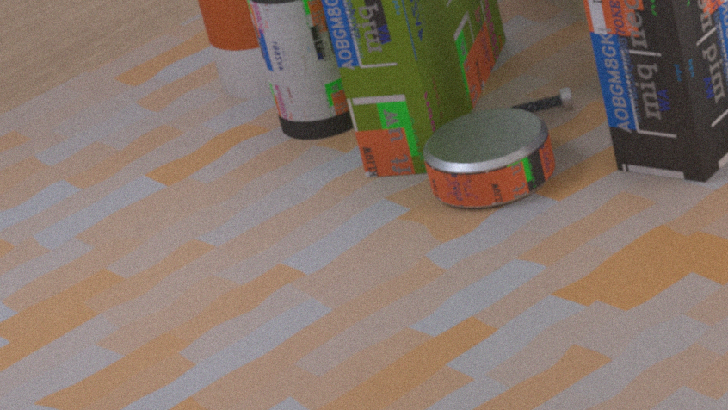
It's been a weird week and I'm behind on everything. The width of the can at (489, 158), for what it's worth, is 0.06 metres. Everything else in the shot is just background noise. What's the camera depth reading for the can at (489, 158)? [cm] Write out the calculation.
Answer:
Actual size = 6.0 cm (given)
Endpoints: (427, 172), (551, 145)
Size in the image = √((551 − 427)² + (172 − 145)²) = 127 px
Focal length ≈ 2620 px
Distance = focal length × actual size ÷ size in the image = 2620 × 6.0 ÷ 127 = 123.8 cm
